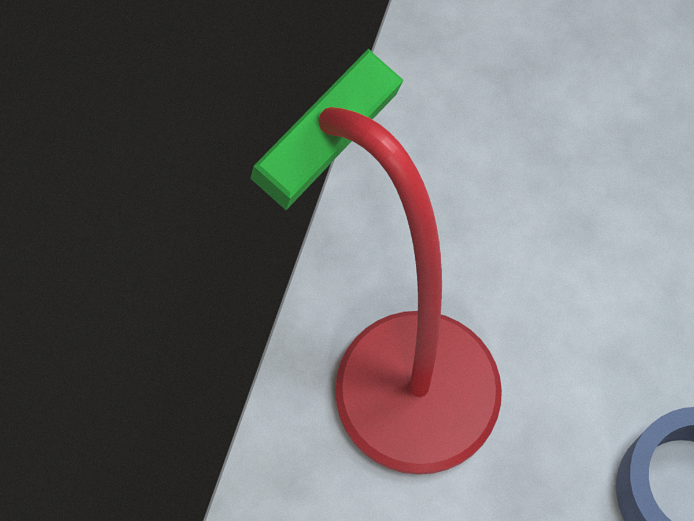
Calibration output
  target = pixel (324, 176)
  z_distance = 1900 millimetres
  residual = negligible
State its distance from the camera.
1900 millimetres

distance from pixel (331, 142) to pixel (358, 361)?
about 303 millimetres

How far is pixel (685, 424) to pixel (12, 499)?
about 1100 millimetres

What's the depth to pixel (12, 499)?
about 1729 millimetres

